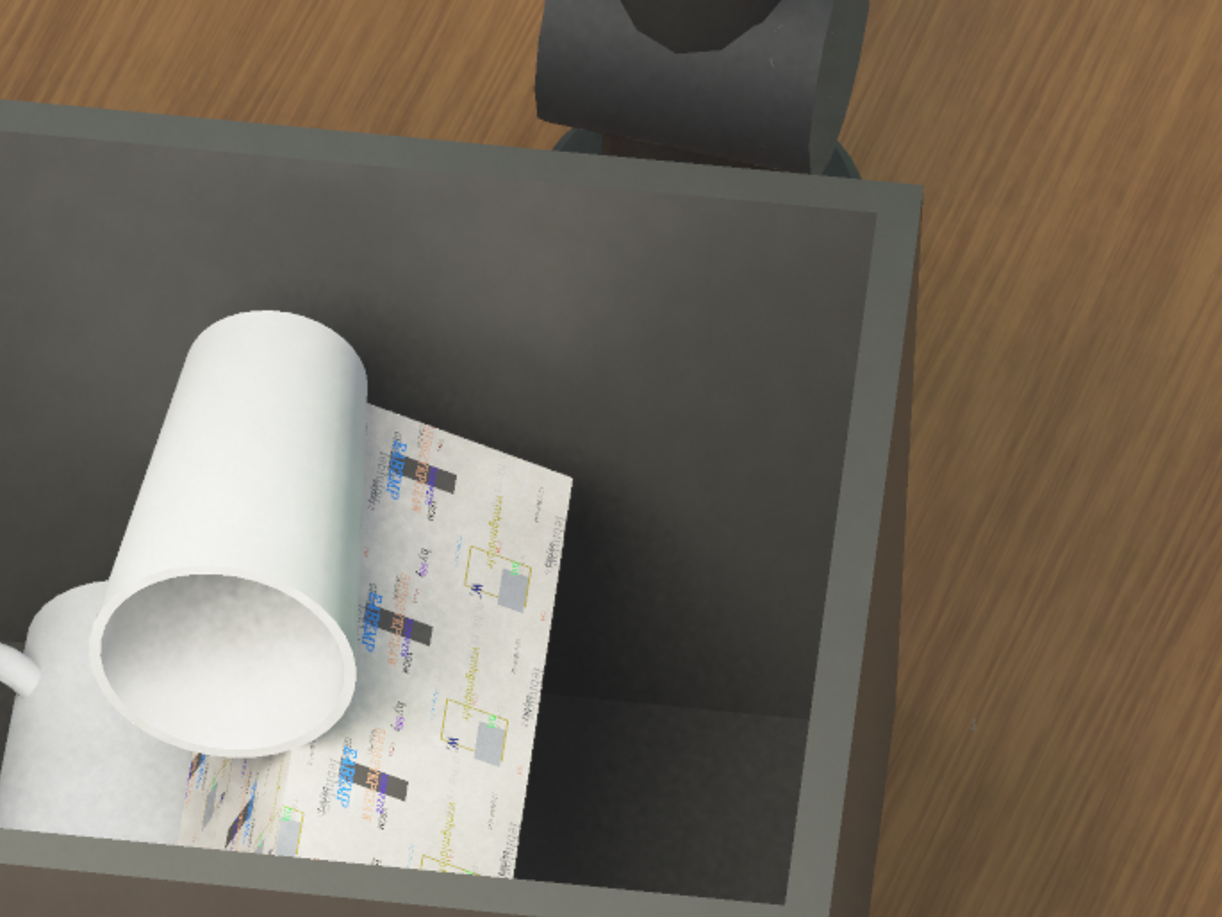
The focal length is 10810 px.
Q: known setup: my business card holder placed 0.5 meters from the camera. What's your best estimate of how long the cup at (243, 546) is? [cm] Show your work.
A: Distance ≈ 289.2 cm
Opposite edges: (218, 755), (237, 314)
Span in the image = √((237 - 218)² + (755 - 314)²) = 441 px
True span = distance × span in the image / focal length = 289.2 × 441 / 10810 = 11.8 cm
